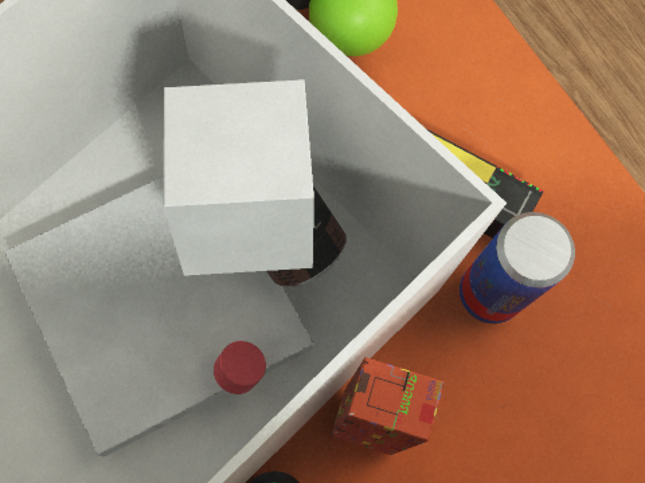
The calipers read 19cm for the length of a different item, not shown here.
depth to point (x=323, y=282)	71cm
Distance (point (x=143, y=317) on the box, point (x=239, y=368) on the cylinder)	9.2cm
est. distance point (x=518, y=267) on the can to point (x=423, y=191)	8.3cm
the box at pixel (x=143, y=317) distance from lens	66.7cm
